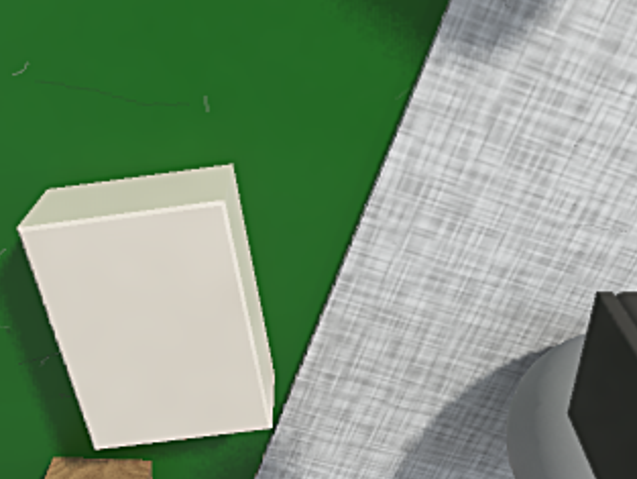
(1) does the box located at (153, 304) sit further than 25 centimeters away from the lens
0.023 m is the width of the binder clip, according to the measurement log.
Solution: No
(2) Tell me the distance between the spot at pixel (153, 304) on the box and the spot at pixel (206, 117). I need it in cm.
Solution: 4.5 centimeters
